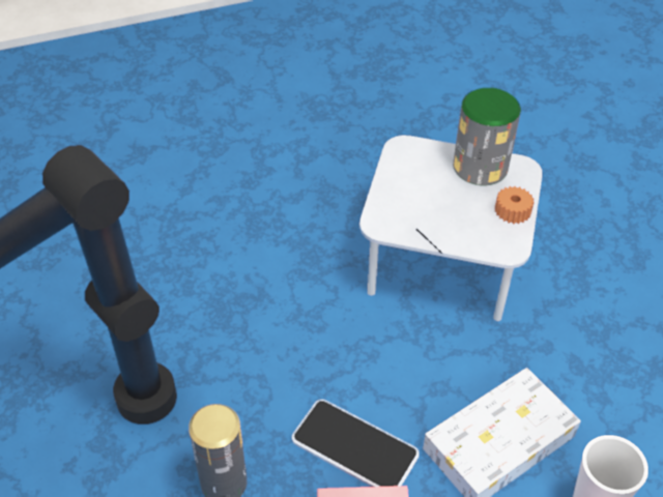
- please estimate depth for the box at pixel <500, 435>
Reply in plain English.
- That's 41.5 in.
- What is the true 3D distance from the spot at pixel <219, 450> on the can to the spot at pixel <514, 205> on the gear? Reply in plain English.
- Roughly 18.7 in in a straight line.
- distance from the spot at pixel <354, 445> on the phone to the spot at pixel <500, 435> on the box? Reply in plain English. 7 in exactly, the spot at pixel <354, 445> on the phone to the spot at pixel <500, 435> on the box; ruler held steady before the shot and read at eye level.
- 7 in, going by the figure you gave.
